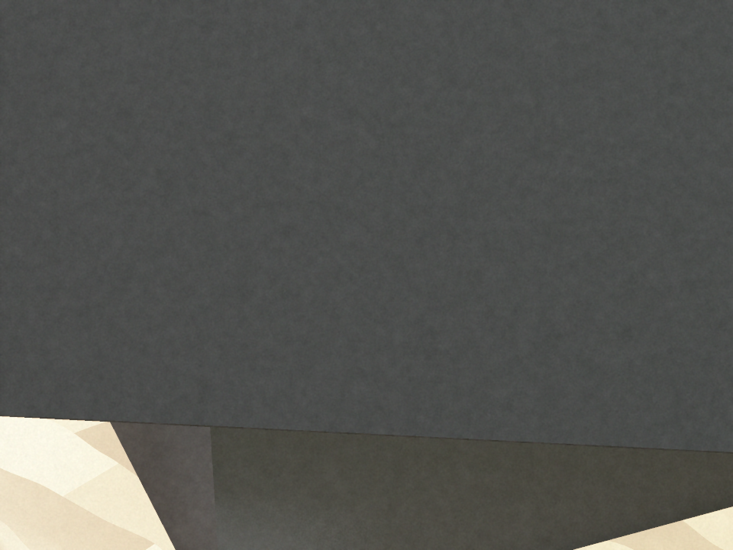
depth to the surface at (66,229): 283 millimeters
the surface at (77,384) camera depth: 297 millimeters
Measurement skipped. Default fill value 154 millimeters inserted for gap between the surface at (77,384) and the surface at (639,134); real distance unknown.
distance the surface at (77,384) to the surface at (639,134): 99 millimeters
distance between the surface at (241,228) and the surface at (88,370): 37 millimeters
